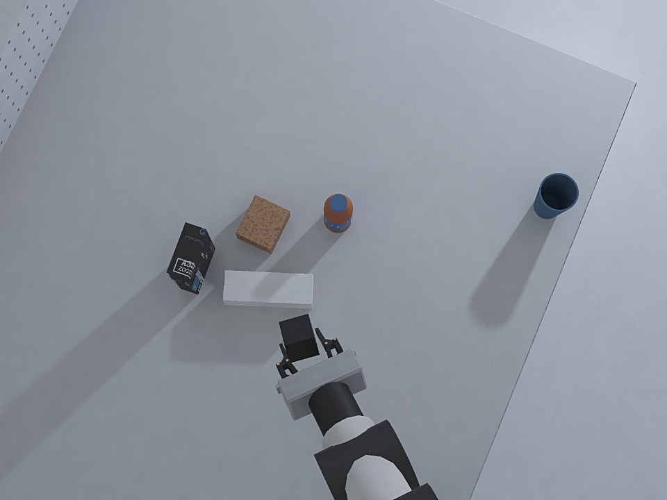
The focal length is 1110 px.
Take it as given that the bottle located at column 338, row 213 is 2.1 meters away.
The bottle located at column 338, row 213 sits 2.1 meters from the camera.
